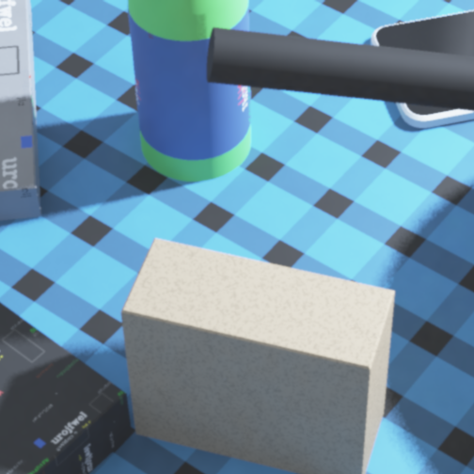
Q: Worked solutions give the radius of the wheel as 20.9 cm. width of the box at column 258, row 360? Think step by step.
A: Distance from the camera: about 61.8 cm
Endpoints: (123, 333), (385, 391)
Span in the image = sqrt((385 - 123)^2 + (391 - 333)^2) = 268 px
Focal length: about 1550 px
Real span = distance from the camera * span in the image / focal length = 61.8 * 268 / 1550 = 10.7 cm
